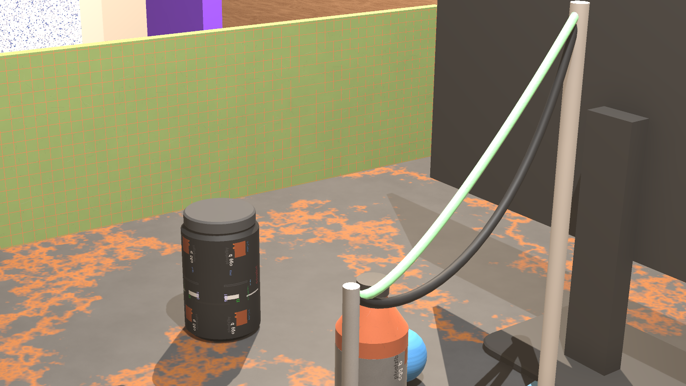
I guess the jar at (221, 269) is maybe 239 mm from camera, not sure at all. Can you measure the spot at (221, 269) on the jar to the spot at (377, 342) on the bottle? 256 mm.
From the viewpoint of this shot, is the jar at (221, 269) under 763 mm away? No.
